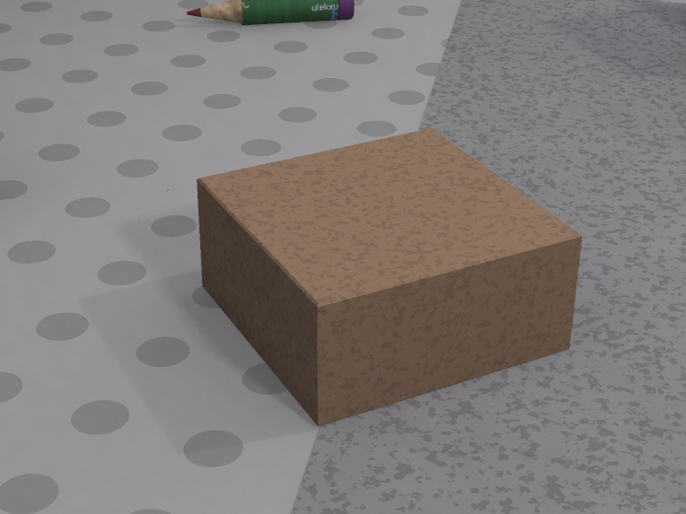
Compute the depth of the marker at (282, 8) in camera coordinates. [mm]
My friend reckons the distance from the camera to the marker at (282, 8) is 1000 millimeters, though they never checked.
768
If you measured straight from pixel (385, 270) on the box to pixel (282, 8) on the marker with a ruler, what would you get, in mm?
372
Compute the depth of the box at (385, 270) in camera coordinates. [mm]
431
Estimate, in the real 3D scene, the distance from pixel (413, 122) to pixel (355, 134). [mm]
33
